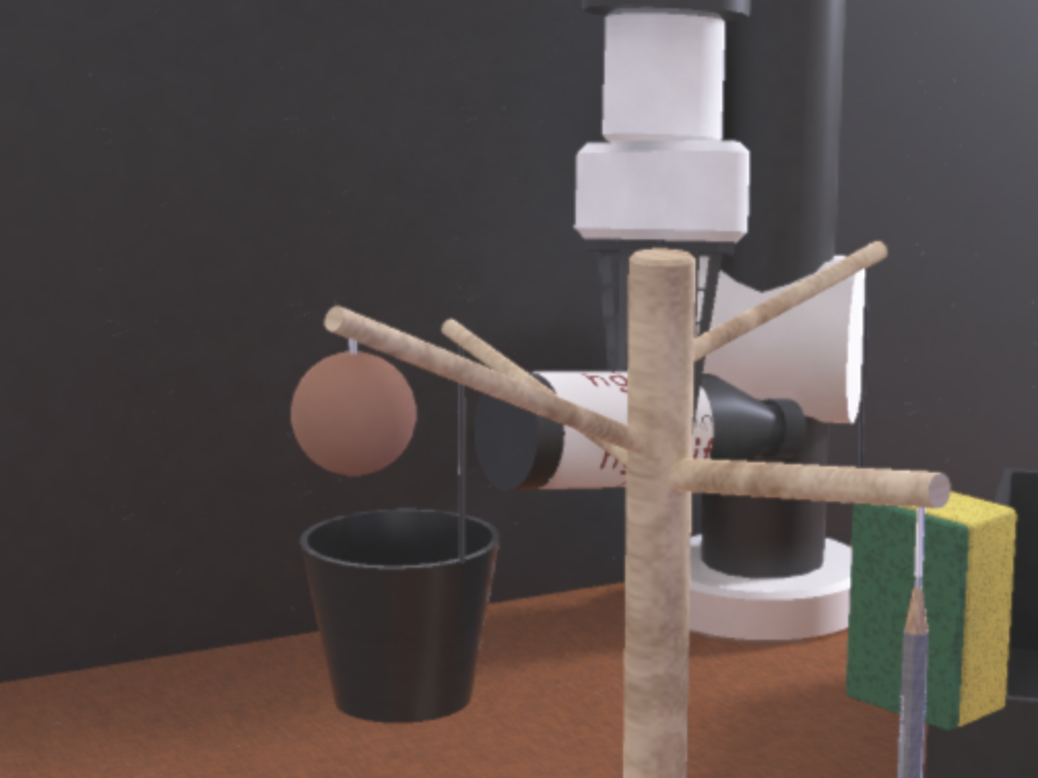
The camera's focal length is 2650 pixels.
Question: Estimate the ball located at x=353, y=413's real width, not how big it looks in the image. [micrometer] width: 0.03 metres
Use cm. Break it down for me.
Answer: Physical size = 3.0 cm (from the question)
So the width is 3.0 cm.
